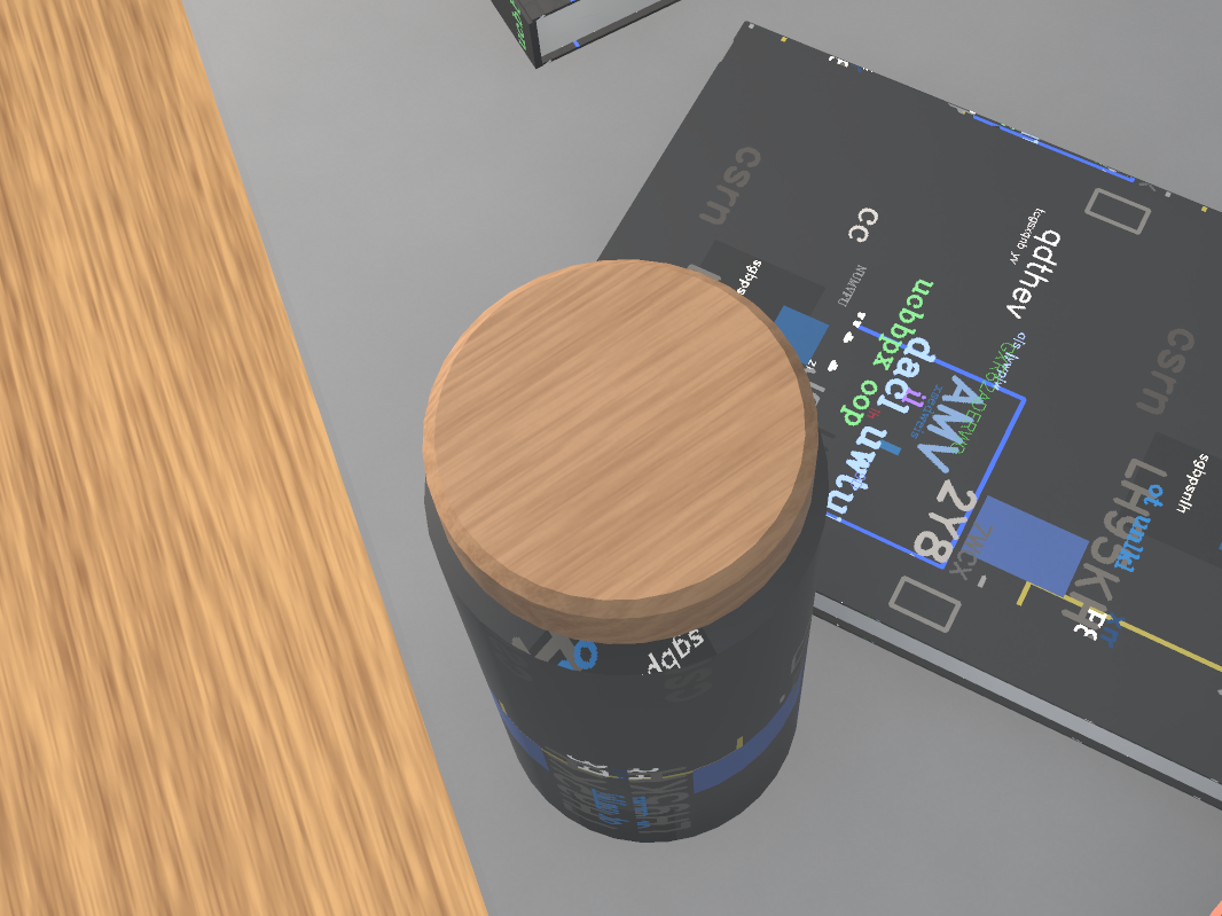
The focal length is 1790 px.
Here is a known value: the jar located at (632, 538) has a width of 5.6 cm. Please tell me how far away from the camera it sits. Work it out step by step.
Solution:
Physical span = 5.6 cm (from the question)
Opposite edges: (438, 559), (820, 543)
Span in the image = sqrt((820 - 438)^2 + (559 - 543)^2) = 382 px
Depth = focal length * physical span / span in the image = 1790 * 5.6 / 382 = 26.2 cm
